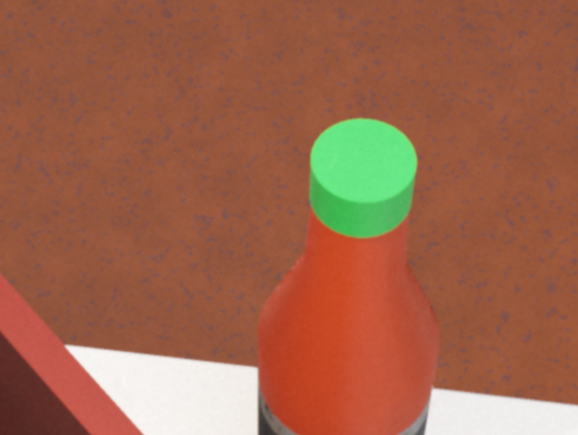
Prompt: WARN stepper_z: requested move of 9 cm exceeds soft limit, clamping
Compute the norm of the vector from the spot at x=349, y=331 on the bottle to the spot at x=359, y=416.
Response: 3.5 cm.

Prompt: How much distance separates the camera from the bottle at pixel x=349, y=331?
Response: 53.3 cm.

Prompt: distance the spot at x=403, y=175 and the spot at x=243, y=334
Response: 130.5 cm.

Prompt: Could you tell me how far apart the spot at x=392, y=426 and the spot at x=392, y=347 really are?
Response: 3.7 cm.

